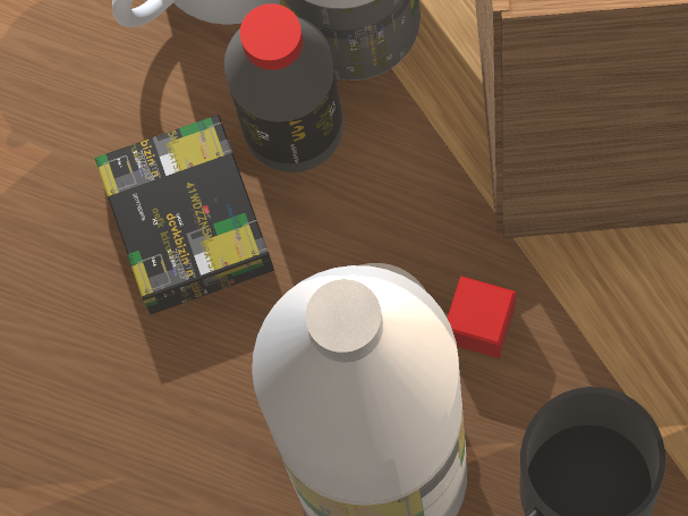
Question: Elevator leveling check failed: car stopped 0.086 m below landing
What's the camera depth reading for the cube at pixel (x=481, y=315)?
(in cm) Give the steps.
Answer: True size ≈ 3.2 cm
Edge pixels: (450, 308), (509, 325)
Size in pixels = √((509 − 450)² + (325 − 308)²) = 61 px
Focal length ≈ 2410 px
Depth = focal length × true size / size in pixels = 2410 × 3.2 / 61 = 126.4 cm
